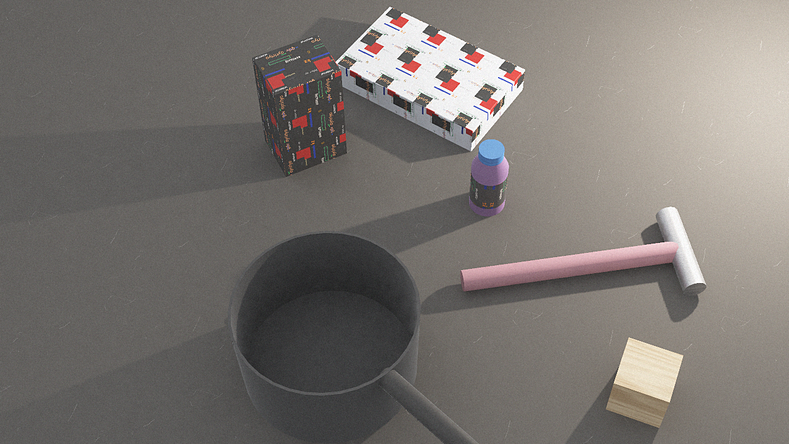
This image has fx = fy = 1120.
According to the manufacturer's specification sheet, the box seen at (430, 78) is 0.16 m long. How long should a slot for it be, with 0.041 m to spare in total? 0.201 m
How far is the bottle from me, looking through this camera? 0.96 m
